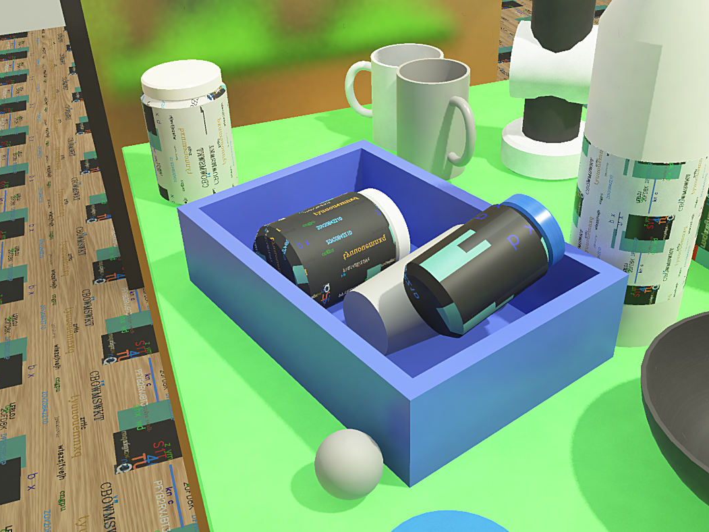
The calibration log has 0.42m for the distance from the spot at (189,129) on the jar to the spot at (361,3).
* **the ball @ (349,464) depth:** 0.463m
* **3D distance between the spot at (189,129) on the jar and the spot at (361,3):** 0.42m
